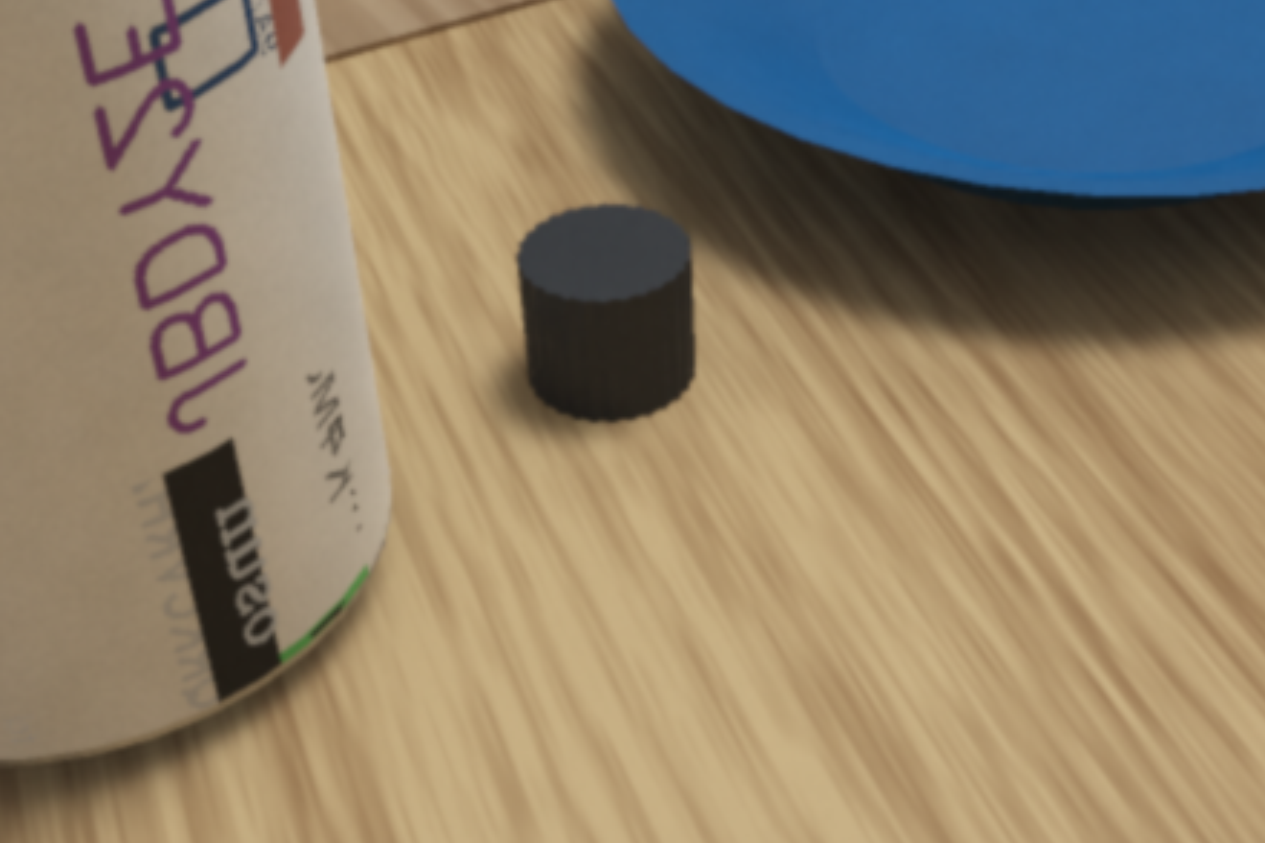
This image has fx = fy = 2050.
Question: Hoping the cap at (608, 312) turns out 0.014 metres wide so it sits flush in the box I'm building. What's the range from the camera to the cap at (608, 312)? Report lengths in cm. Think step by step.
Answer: Actual span ≈ 1.9 cm
Edges: (526, 316), (692, 309)
Span in pixels = √((692 − 526)² + (316 − 309)²) = 166 px
Distance from the camera = focal length × actual span / span in pixels = 2050 × 1.9 / 166 = 23.5 cm
